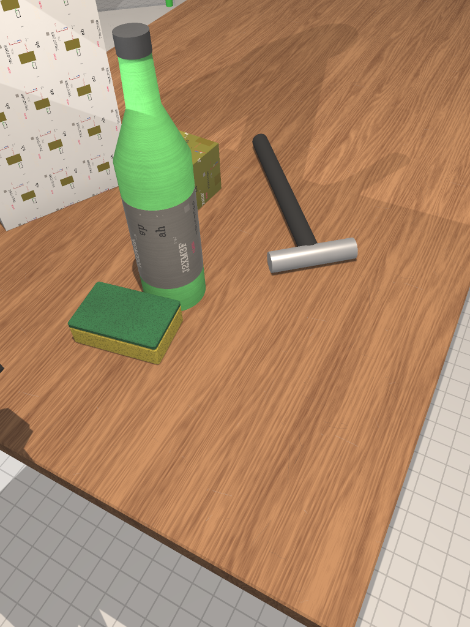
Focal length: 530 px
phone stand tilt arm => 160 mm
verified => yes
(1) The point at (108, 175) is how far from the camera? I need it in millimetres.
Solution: The distance between the lens and the point at (108, 175) is 775 mm.
